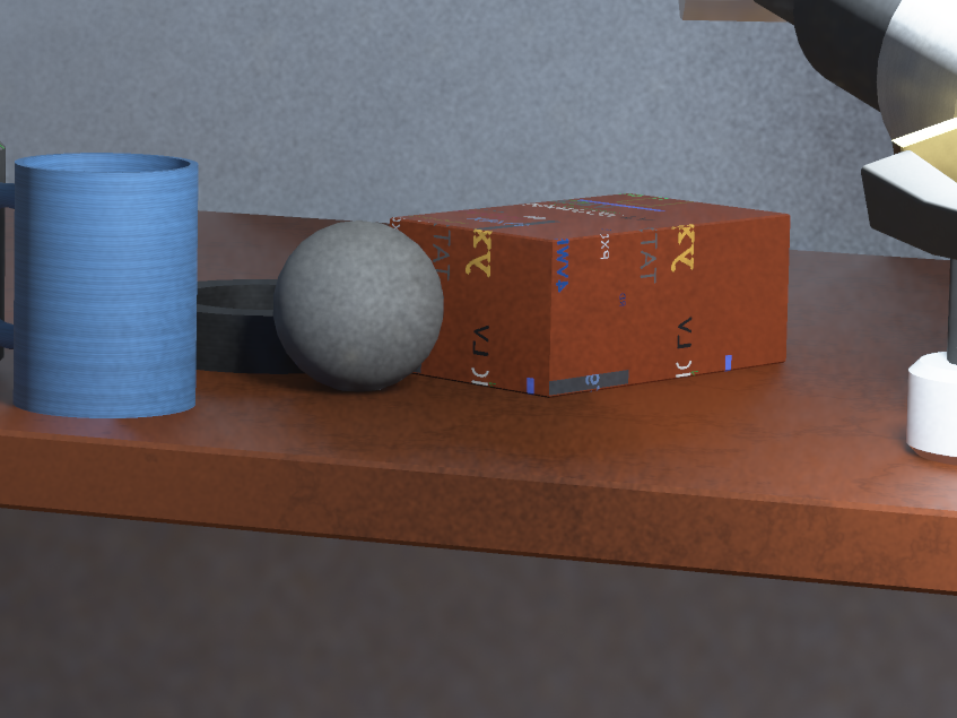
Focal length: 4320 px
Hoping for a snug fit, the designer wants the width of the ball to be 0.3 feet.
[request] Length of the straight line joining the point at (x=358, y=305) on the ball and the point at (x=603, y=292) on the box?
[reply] ~0.4 feet
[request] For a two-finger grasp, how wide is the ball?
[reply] About 0.2 feet across.
